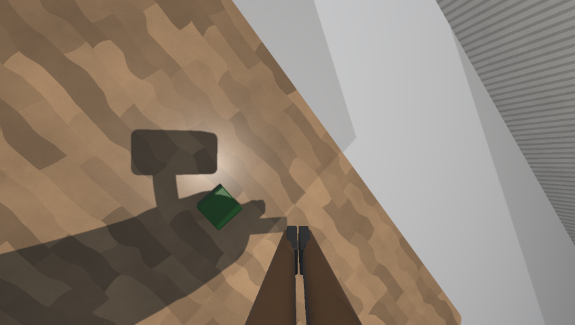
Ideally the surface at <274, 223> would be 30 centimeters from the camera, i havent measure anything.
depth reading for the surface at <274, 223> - 26 centimeters
